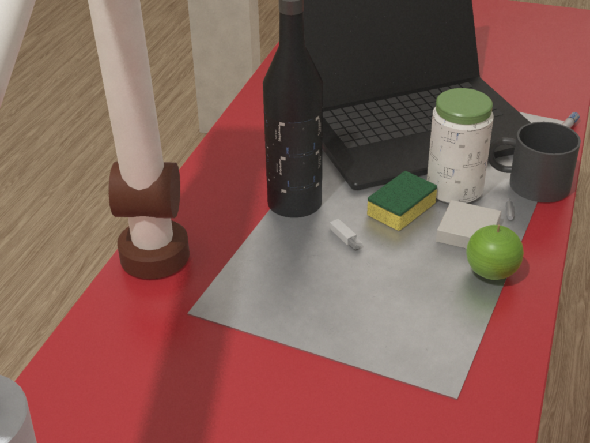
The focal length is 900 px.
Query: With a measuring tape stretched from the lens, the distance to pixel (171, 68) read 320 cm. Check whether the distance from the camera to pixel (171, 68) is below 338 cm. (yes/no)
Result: Yes
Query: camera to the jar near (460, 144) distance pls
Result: 109.2 cm
